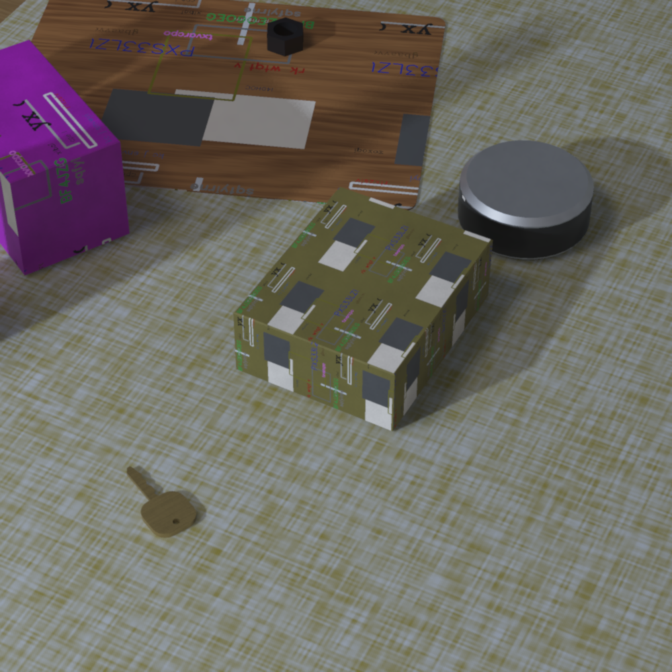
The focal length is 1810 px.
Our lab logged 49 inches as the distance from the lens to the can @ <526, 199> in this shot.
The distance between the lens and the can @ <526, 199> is 49 inches.
